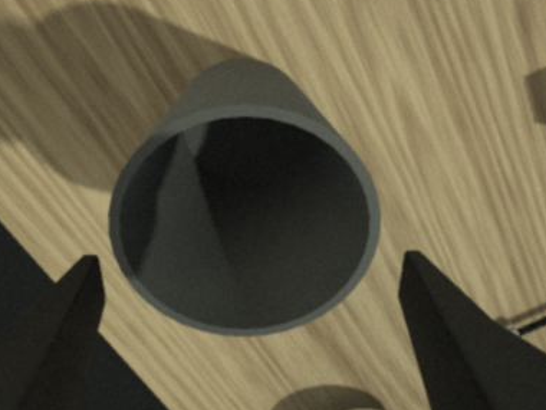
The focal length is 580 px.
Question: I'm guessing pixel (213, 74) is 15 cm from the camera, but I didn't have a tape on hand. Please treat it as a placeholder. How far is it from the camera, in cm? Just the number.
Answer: 18.8

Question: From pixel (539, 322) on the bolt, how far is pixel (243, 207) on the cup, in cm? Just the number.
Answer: 15.6

